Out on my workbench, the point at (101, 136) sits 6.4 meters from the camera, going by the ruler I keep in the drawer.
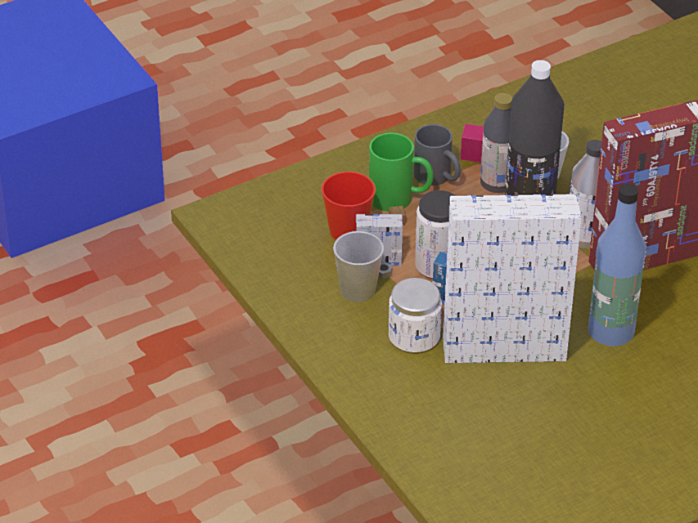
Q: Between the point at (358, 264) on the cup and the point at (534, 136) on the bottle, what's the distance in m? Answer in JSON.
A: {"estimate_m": 0.51}
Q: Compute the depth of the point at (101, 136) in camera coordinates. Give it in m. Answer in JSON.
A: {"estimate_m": 6.4}
